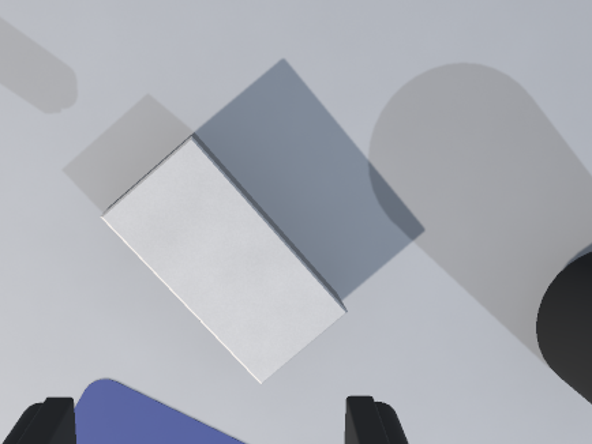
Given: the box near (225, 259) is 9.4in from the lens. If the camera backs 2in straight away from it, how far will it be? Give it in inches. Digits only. 11.4
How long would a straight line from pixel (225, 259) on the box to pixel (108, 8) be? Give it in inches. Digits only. 4.3
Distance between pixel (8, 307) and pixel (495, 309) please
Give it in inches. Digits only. 8.4
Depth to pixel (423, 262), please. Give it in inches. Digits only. 10.9
